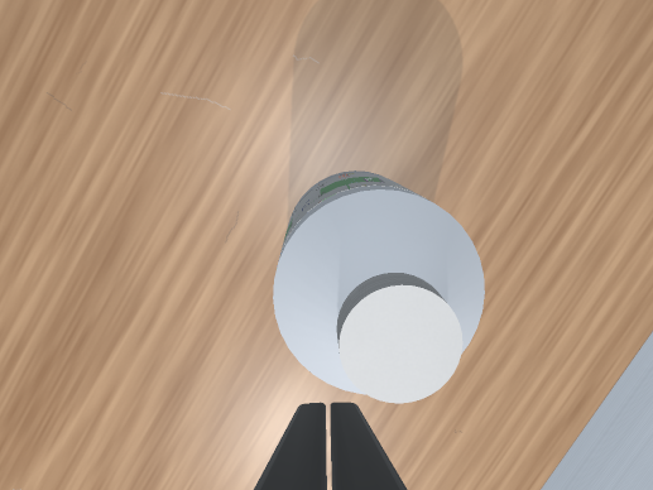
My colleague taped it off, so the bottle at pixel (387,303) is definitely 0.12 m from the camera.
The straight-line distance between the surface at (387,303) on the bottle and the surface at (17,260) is 0.19 m.
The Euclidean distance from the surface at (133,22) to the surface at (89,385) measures 0.155 m.
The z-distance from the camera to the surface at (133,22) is 0.23 m.
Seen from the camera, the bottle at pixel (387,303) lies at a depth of 0.12 m.
